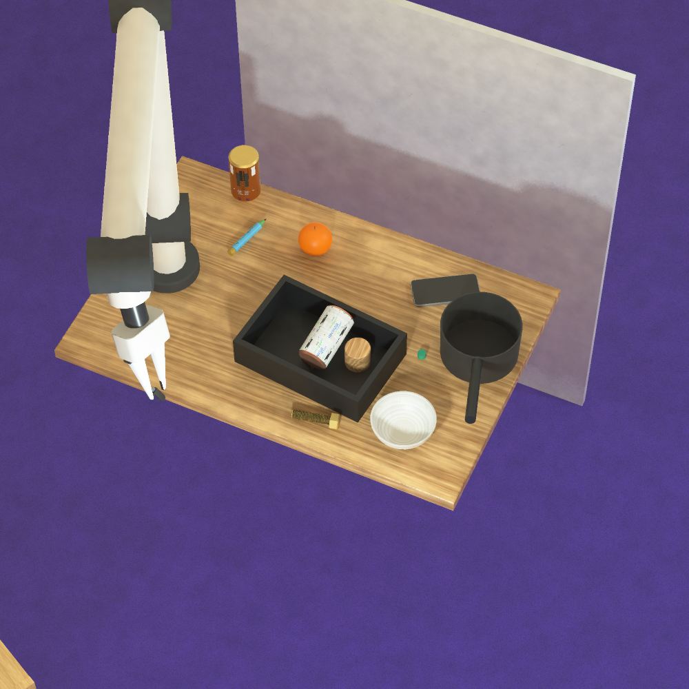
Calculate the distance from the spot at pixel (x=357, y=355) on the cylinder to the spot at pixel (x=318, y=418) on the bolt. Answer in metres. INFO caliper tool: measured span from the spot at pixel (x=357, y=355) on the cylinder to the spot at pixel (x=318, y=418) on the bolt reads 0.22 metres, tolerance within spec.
It comes to 0.22 meters.
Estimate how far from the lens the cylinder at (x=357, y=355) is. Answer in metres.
5.97 meters.
